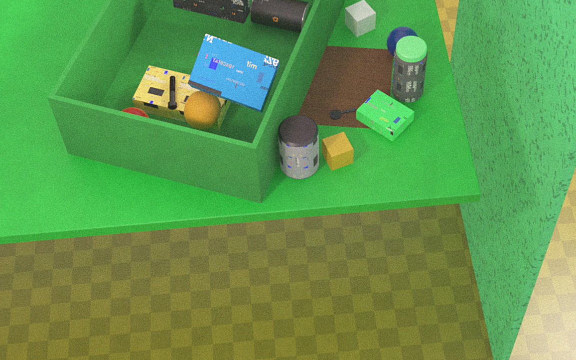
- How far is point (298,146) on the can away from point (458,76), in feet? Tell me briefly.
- Straight line: 3.3 feet.
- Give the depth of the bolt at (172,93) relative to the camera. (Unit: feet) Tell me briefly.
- Roughly 6.3 feet.
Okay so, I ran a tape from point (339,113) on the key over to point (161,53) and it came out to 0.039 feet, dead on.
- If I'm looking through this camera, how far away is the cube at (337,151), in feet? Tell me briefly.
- That's 6.1 feet.
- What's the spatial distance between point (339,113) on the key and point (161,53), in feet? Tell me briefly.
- That 0.039 feet doesn't fit this picture. I'd estimate 1.3 feet.
